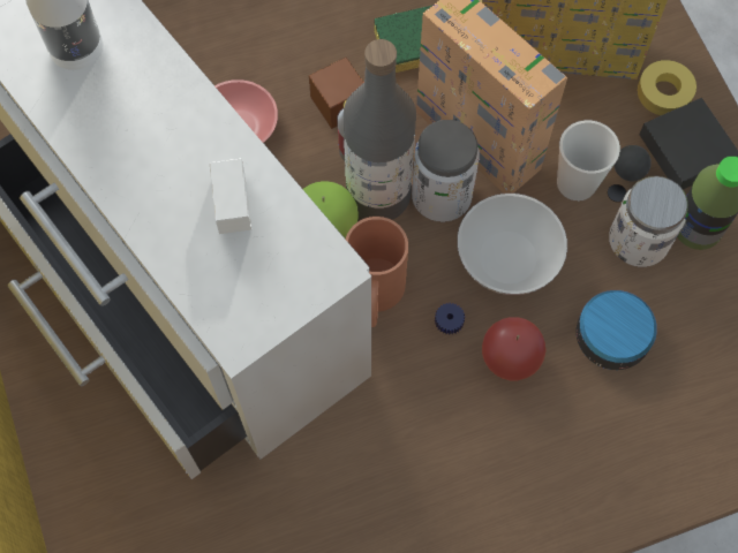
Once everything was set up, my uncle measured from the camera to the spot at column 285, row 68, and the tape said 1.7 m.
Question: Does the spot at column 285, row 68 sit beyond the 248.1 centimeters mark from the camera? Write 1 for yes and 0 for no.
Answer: 0

